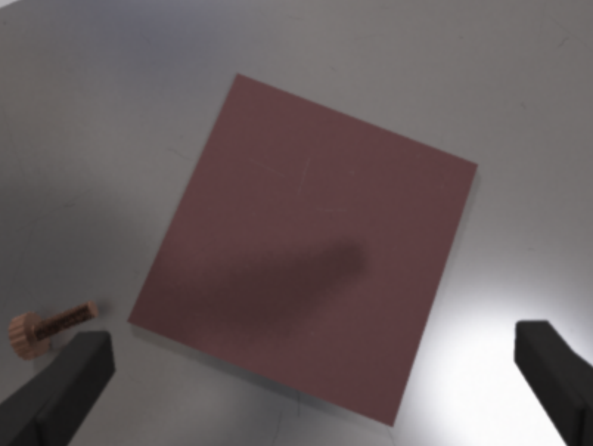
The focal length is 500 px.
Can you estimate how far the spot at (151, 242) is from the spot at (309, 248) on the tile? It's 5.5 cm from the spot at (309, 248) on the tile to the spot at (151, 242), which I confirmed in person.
5.5 cm
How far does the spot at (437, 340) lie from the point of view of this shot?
~17.5 cm
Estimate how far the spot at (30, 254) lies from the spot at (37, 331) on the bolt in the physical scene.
~2.8 cm
